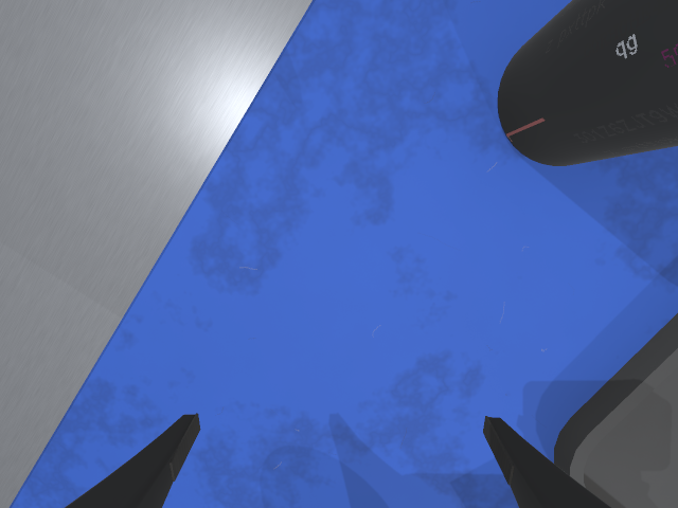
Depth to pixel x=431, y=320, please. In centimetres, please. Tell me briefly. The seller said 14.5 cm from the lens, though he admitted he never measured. Along the camera's viewing axis, pixel x=431, y=320 is 19.6 cm out.
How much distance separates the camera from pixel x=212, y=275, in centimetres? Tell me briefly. In camera coordinates, pixel x=212, y=275 has a depth of 19.6 cm.
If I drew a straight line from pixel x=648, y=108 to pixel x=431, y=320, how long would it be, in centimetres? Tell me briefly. Measured point to point, pixel x=648, y=108 and pixel x=431, y=320 are 12.9 cm apart.
